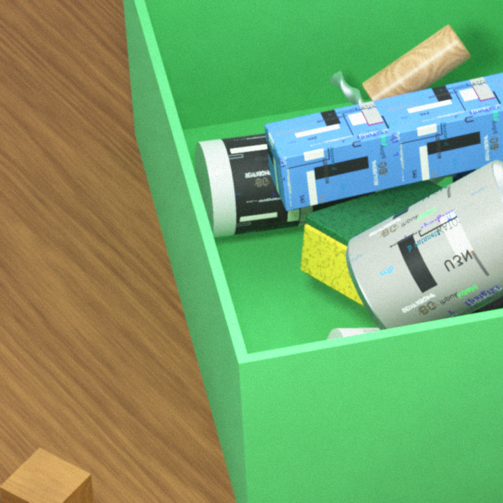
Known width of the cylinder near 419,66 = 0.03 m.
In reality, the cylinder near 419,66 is 0.03 m wide.
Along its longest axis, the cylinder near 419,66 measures 0.08 m.
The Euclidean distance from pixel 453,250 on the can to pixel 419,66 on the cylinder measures 0.3 m.
